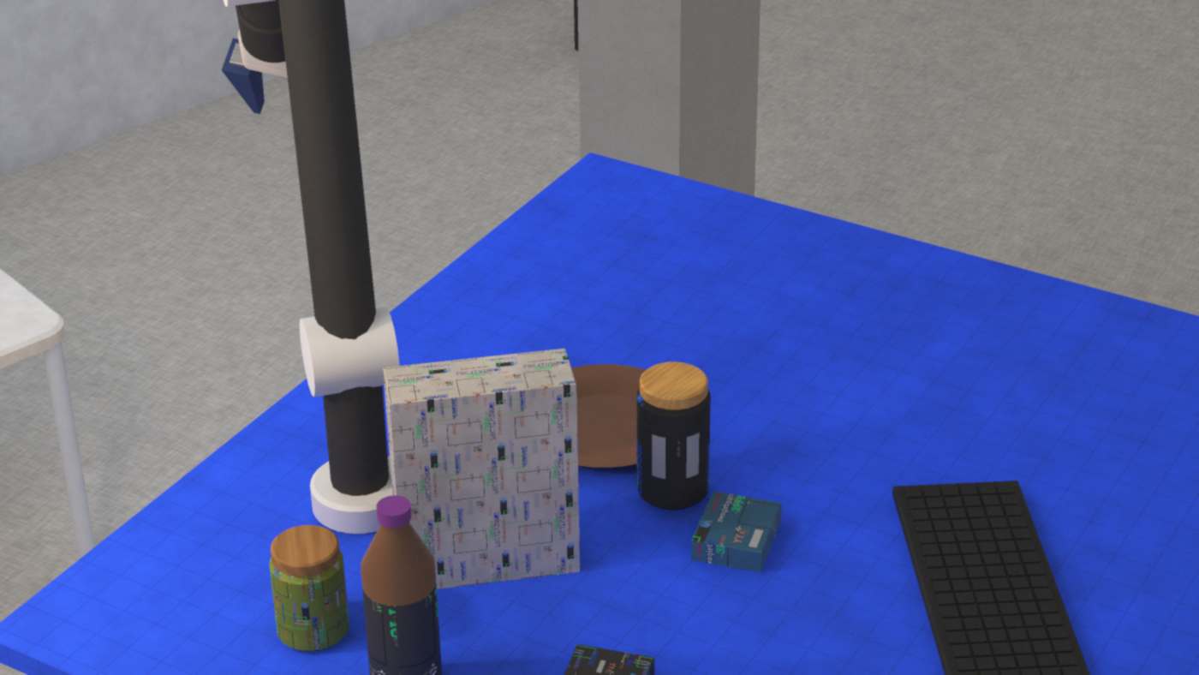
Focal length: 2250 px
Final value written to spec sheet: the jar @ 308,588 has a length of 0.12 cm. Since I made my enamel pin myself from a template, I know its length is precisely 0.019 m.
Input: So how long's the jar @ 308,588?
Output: About 0.12 m, going by the photo. Is 0.12 cm a typo?
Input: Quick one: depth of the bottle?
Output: 1.97 m
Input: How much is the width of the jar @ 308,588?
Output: 0.07 m
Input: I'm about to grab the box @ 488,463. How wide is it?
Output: 0.18 m
